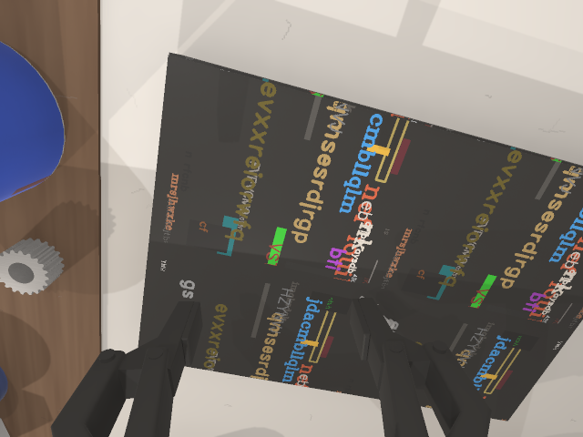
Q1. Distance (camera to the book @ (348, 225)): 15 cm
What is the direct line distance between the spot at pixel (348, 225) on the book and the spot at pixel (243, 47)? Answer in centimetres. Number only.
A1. 9

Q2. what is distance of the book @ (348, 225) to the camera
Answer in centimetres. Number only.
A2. 15

